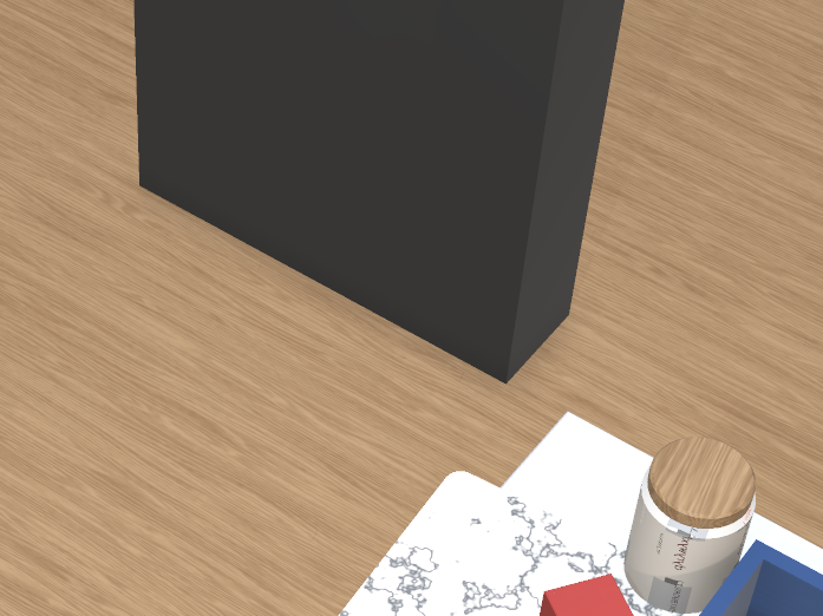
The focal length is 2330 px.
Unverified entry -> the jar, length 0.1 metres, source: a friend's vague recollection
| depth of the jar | 1.6 metres |
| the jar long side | 0.13 metres |
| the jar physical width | 0.08 metres |
